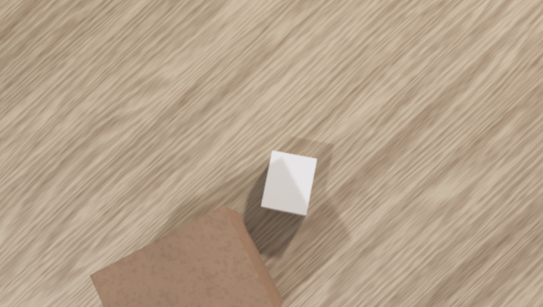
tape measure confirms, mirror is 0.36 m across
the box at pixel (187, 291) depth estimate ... 0.33 m
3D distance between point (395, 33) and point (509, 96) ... 0.1 m
